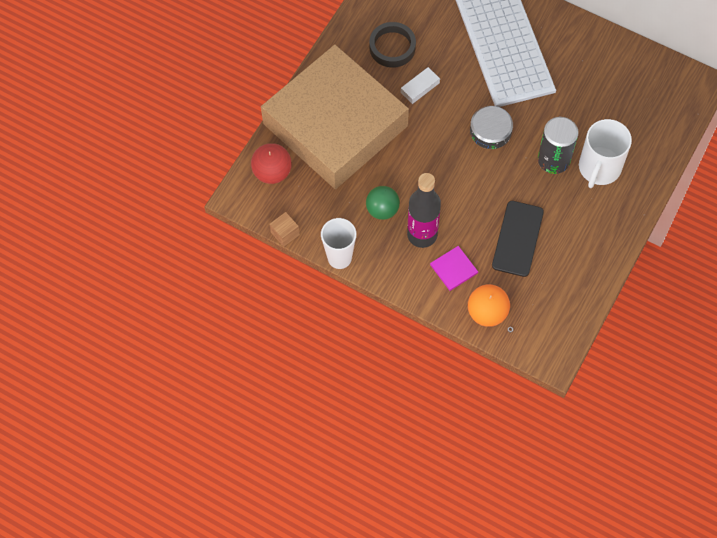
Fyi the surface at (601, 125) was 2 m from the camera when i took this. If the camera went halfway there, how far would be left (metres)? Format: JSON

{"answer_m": 1}

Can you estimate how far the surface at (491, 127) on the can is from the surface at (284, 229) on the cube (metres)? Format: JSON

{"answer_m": 0.34}

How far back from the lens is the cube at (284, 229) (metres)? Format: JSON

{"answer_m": 1.98}

